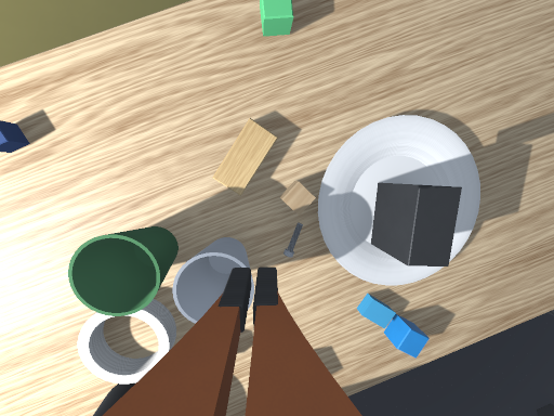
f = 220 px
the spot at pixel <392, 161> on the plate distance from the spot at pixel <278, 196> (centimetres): 14.7
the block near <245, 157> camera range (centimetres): 24.1
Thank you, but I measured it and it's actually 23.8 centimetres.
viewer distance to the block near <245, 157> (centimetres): 23.8
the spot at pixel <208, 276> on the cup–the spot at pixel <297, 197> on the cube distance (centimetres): 13.3
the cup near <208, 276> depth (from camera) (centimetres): 24.8
